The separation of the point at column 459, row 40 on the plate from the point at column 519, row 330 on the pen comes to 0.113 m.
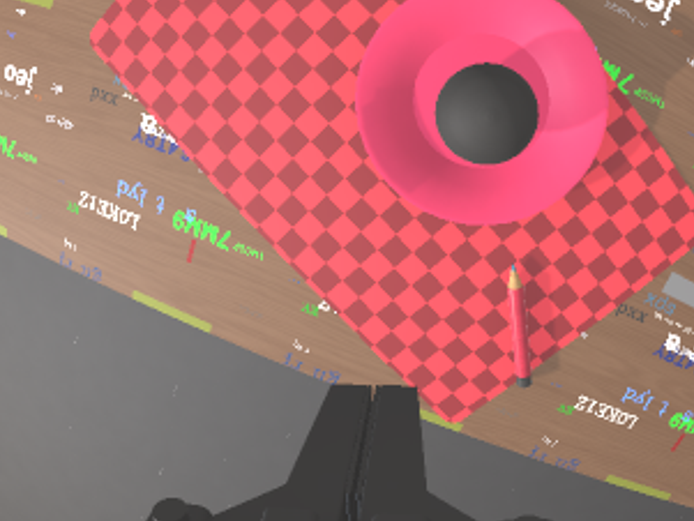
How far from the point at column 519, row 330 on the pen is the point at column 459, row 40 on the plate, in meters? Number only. 0.113
